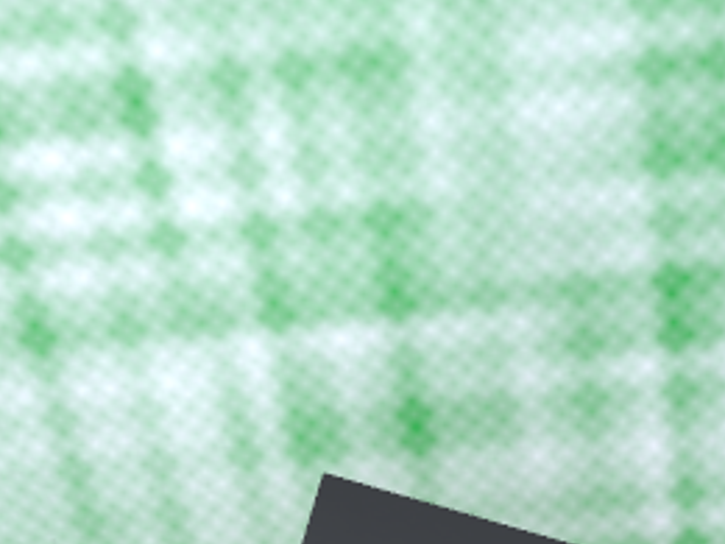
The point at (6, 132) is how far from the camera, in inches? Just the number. 5
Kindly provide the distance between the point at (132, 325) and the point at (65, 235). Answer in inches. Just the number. 0.3
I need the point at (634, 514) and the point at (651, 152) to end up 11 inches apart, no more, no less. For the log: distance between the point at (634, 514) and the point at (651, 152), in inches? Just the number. 1.3
